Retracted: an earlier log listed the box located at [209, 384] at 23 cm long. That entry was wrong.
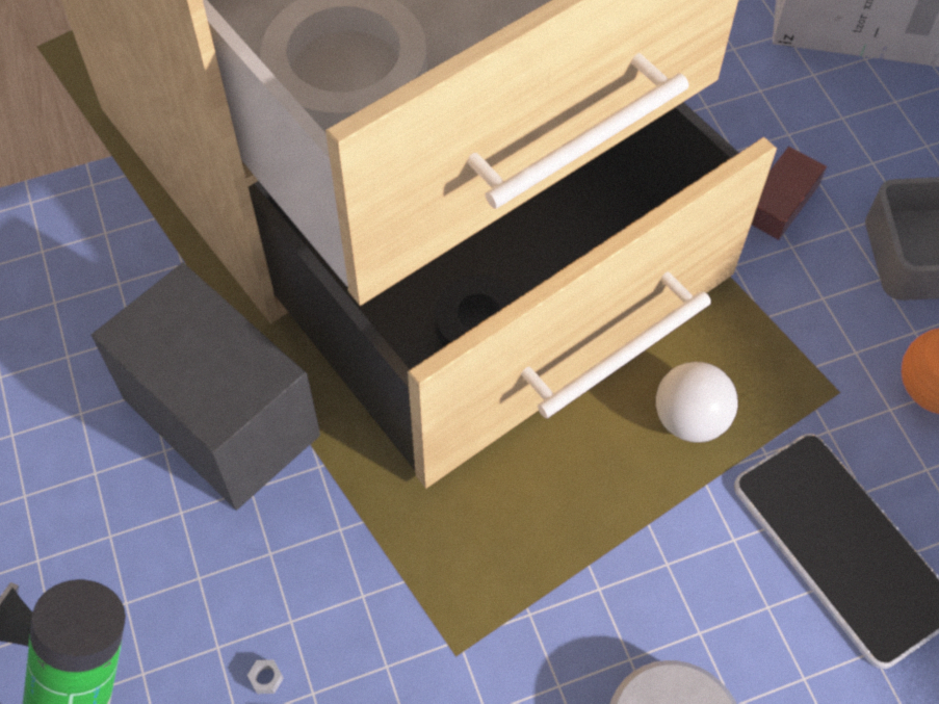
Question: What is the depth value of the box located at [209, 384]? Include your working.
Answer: Real size ≈ 15.8 cm
Edge pixels: (131, 302), (290, 462)
Size in pixels = sqrt((290 - 131)^2 + (462 - 302)^2) = 226 px
Focal length ≈ 1270 px
Distance = focal length * real size / size in pixels = 1270 * 15.8 / 226 = 88.8 cm
